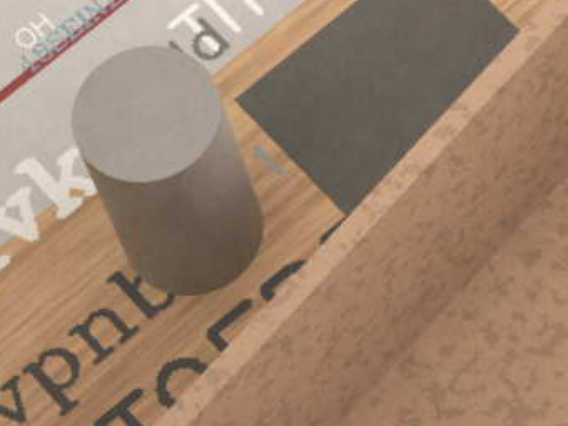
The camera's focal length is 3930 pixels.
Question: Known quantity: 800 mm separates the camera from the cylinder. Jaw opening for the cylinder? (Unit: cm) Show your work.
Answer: Distance ≈ 80.0 cm (given)
Edge pixels: (103, 200), (235, 141)
Span in pixels = √((235 - 103)² + (200 - 141)²) = 145 px
Real span = distance × span in pixels / focal length = 80.0 × 145 / 3930 = 3.0 cm
